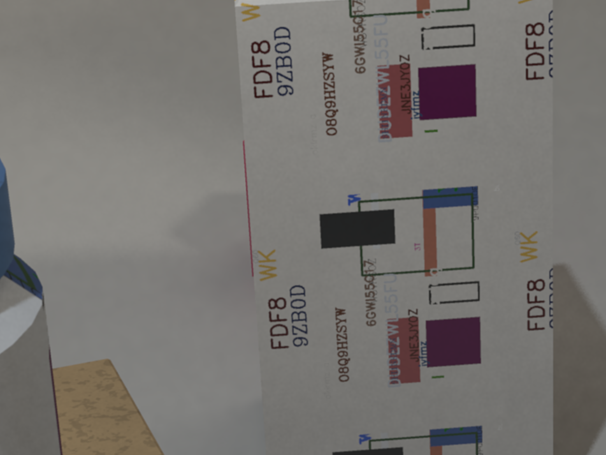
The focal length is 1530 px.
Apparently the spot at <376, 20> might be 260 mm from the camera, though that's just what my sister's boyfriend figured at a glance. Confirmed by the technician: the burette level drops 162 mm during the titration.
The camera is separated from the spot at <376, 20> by 304 mm.
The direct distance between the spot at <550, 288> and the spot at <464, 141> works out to 38 mm.
